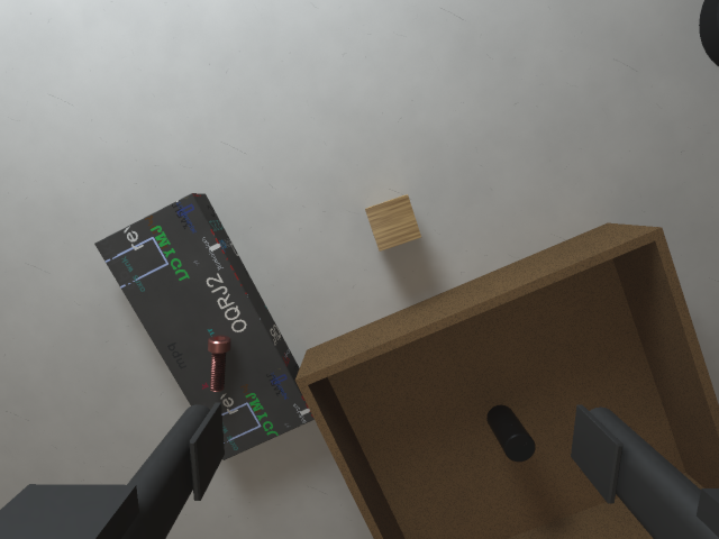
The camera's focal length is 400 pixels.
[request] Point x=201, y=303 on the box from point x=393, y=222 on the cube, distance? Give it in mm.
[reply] 179
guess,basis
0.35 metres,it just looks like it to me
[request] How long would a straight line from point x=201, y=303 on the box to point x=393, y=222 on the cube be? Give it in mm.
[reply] 179
